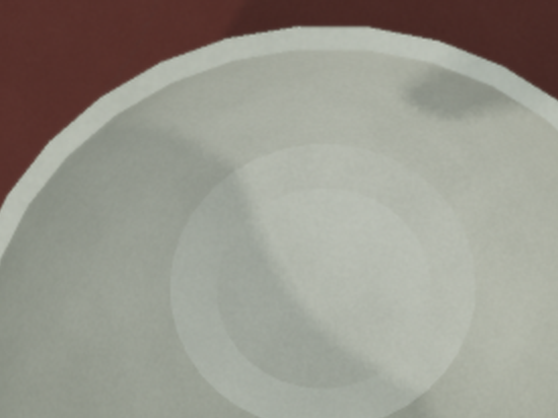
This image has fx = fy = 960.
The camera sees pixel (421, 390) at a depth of 19.5 centimeters.
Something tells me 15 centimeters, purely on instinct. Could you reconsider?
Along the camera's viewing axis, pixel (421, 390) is 19.5 centimeters out.
